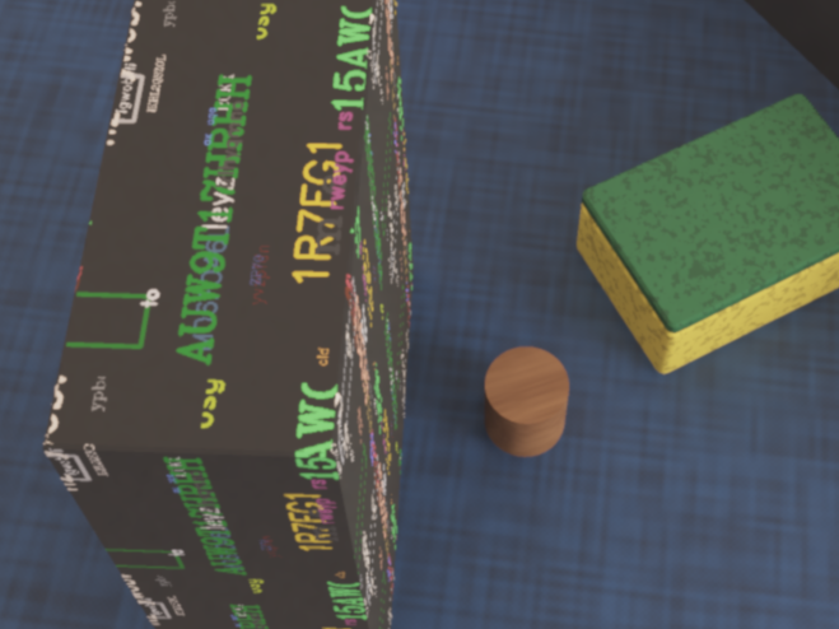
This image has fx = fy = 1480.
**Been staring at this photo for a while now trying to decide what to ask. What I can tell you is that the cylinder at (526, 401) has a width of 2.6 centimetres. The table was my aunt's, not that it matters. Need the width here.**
2.6 centimetres.

